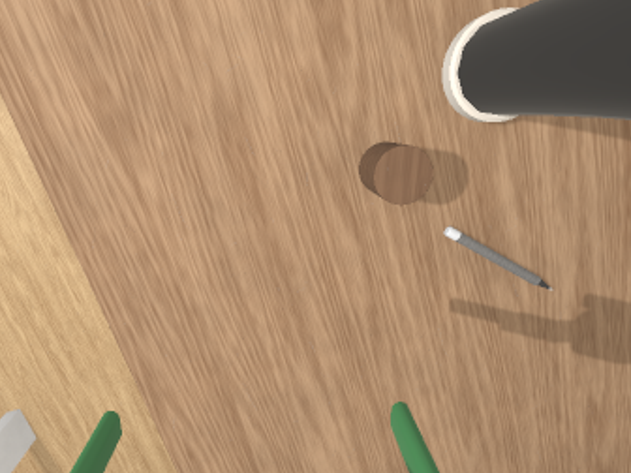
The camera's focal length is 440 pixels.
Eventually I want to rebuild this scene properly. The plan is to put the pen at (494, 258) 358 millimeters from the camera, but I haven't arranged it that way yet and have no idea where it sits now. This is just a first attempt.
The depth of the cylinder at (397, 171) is 369 millimeters.
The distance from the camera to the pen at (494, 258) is 456 millimeters.
